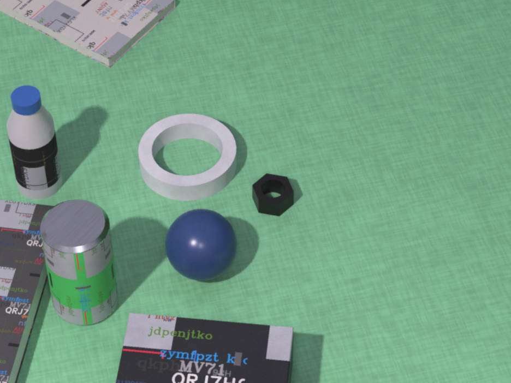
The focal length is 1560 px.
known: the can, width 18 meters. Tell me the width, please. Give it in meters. About 0.06 meters, going by the photo. Is 18 meters a typo?
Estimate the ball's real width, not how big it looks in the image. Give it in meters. about 0.07 meters
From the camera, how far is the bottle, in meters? about 1.59 meters
